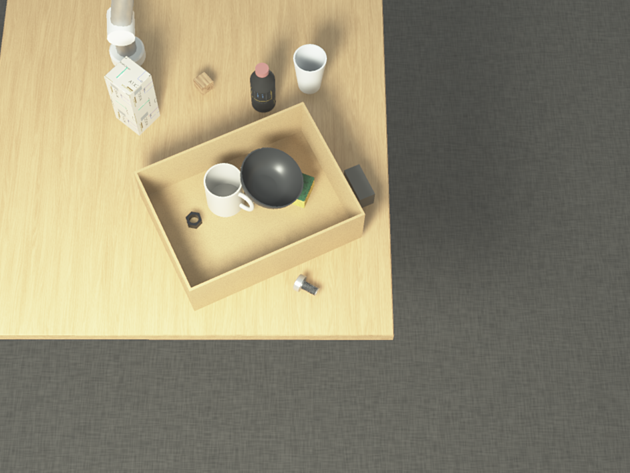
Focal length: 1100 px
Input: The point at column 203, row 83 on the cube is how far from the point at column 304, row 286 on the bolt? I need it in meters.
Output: The point at column 304, row 286 on the bolt and the point at column 203, row 83 on the cube are 0.54 meters apart.
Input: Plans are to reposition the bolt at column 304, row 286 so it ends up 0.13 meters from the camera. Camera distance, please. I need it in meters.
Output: Relative to the camera, the bolt at column 304, row 286 sits at a depth of 2.35 meters.
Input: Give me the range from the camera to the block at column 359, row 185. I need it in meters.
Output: The distance between the lens and the block at column 359, row 185 is 2.42 meters.
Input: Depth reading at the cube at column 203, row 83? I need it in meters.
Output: The distance between the lens and the cube at column 203, row 83 is 2.53 meters.
